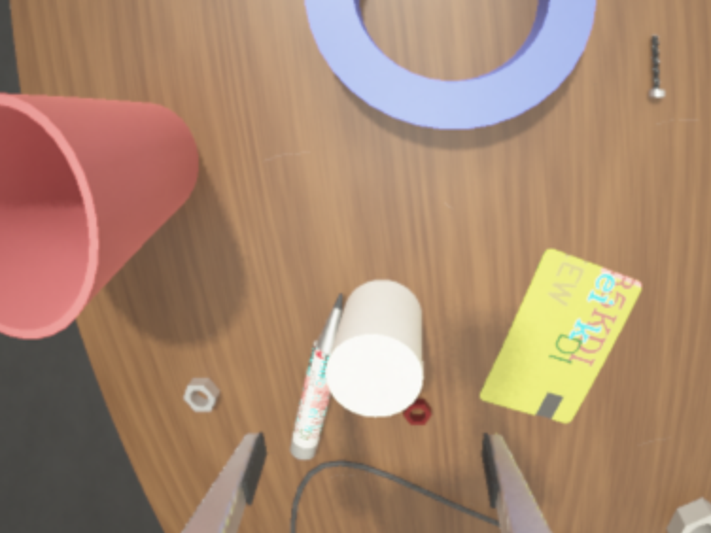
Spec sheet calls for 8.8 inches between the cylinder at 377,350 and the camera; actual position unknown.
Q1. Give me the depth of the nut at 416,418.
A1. 10.8 inches

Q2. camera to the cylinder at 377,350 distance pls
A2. 8.1 inches

